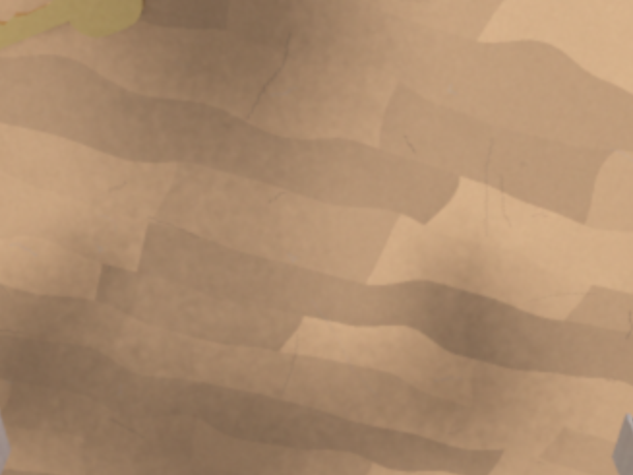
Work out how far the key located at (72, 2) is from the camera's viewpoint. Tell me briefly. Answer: The distance between the lens and the key located at (72, 2) is 18.7 centimetres.
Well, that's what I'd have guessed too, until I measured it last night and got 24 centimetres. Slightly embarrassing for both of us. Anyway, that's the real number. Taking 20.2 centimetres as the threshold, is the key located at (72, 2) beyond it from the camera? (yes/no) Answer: yes
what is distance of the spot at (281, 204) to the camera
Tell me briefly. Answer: The distance between the lens and the spot at (281, 204) is 28.1 centimetres.
